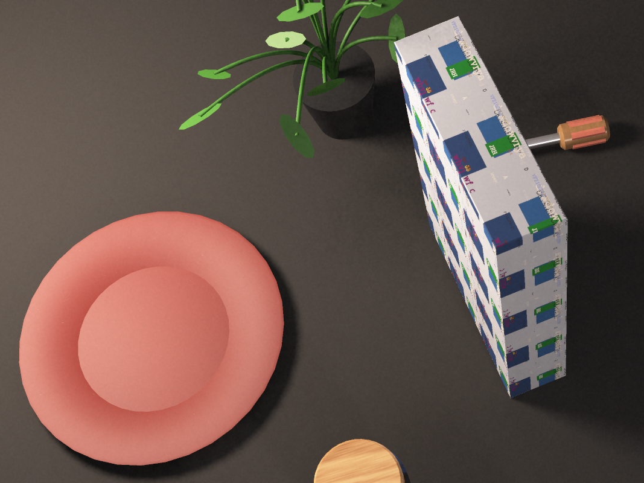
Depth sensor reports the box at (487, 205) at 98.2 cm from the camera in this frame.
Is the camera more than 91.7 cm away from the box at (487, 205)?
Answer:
Yes
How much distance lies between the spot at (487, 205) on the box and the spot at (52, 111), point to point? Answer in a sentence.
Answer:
It comes to 70.2 cm.
